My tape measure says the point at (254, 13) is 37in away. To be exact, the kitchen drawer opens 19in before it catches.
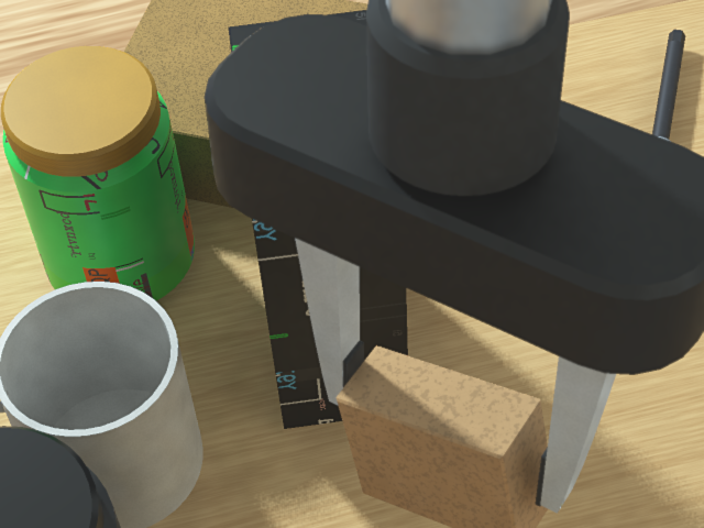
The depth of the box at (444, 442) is 22in.
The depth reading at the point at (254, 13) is 37in.
